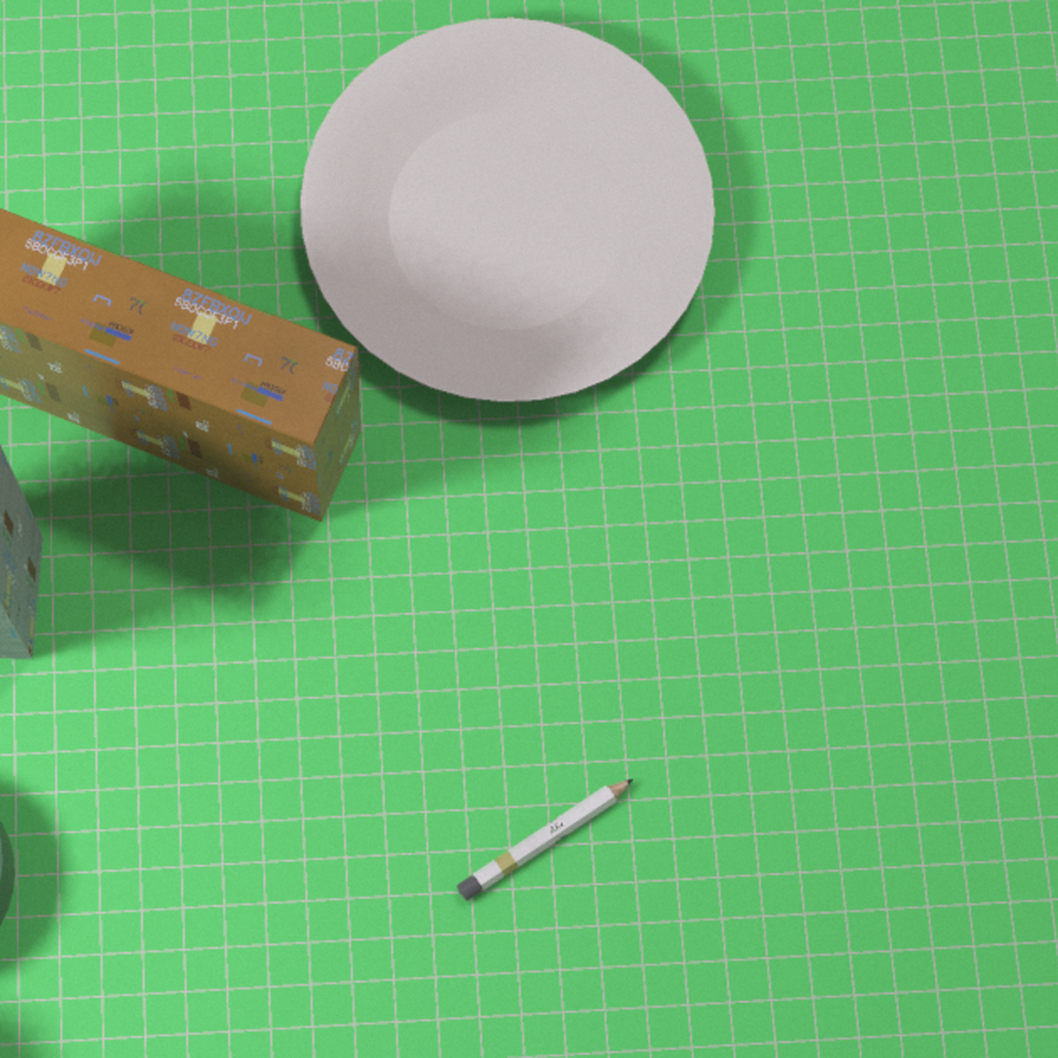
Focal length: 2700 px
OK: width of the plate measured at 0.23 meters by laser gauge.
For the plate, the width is 0.23 meters.
